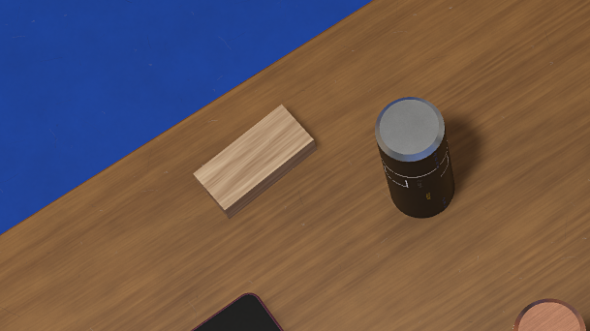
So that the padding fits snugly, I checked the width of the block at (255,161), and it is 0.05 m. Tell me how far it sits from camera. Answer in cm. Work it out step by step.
True span = 5.0 cm, as given
Edges: (237, 138), (272, 183)
Apparent span = √((272 − 237)² + (183 − 138)²) = 57 px
Focal length ≈ 1880 px
Depth = focal length × true span ÷ apparent span = 1880 × 5.0 ÷ 57 = 164.9 cm
